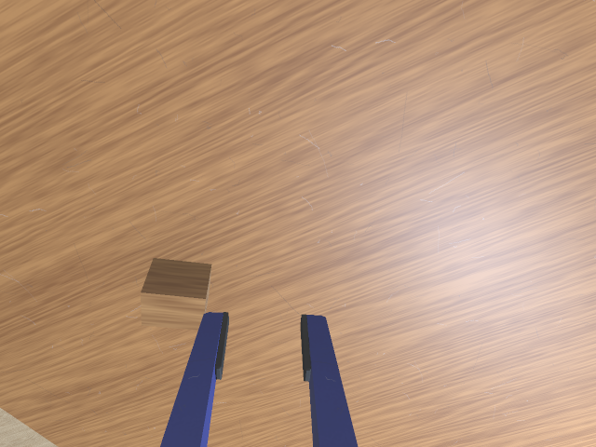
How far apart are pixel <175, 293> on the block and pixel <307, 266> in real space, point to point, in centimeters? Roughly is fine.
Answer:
It comes to 8 centimeters.
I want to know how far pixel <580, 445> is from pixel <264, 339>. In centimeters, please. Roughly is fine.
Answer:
About 31 centimeters, straight-line.
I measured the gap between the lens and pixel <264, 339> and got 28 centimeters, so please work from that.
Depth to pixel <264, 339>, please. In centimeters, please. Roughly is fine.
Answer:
28 centimeters from the camera.
